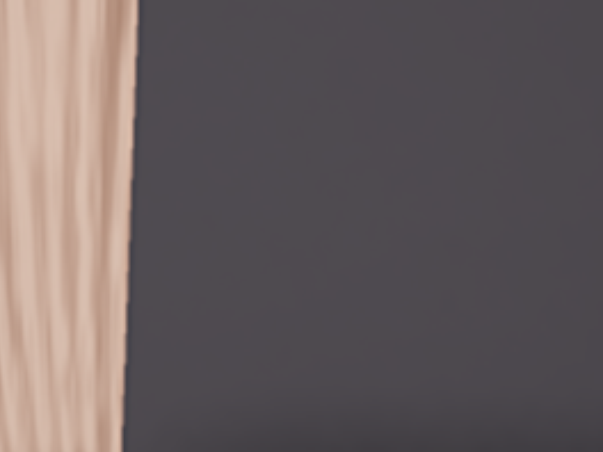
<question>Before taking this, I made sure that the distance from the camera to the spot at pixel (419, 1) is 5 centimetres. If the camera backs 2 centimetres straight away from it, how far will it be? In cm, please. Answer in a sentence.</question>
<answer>Going by the figure you gave, it's 7 centimetres.</answer>
